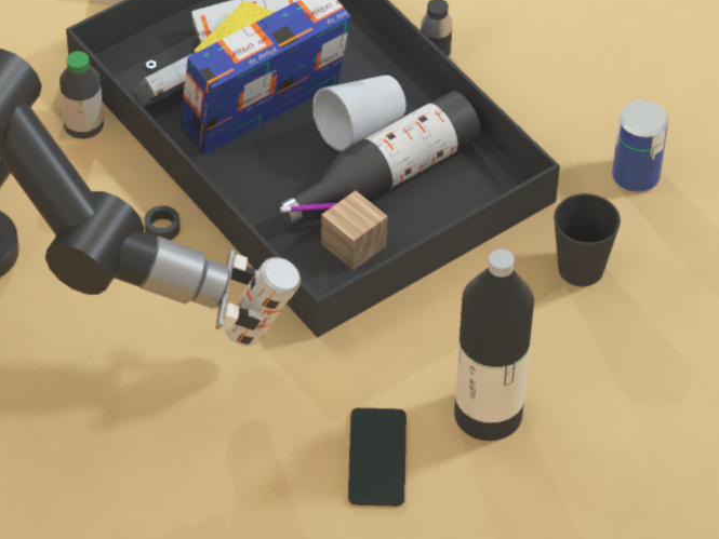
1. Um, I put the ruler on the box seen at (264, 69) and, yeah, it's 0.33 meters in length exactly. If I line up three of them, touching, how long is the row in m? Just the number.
0.99
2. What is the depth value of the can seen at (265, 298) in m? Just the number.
4.41
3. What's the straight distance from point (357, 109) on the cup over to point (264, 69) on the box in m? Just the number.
0.18
